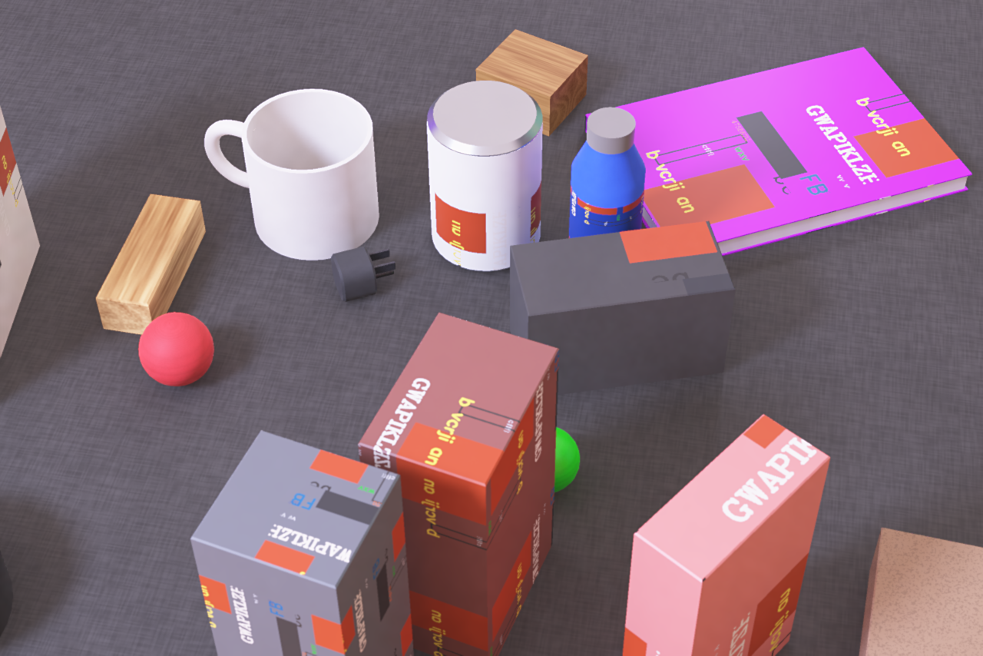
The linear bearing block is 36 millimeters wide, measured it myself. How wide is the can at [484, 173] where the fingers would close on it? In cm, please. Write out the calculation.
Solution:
Depth ≈ 106.9 cm
Opposite edges: (429, 176), (541, 176)
Span in pixels = 541 - 429 = 112 px
Focal length ≈ 1650 px
Real span = depth · span in pixels / focal length = 106.9 · 112 / 1650 = 7.3 cm
